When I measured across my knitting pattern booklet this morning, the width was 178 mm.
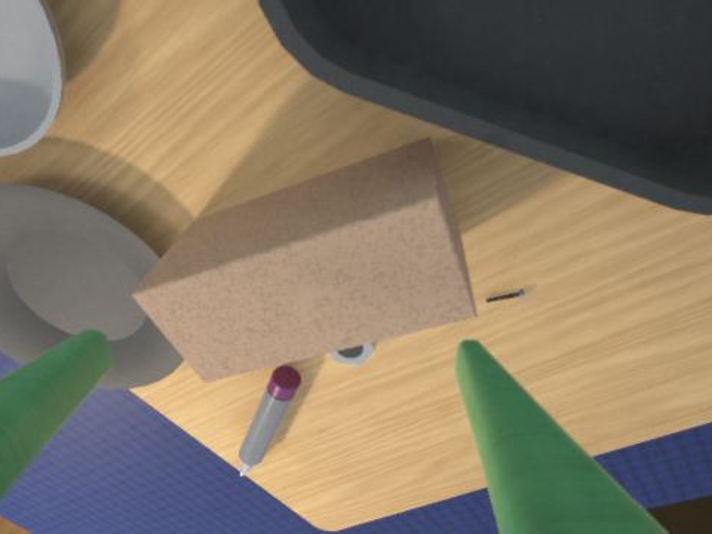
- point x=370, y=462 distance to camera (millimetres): 337
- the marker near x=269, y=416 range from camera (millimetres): 287
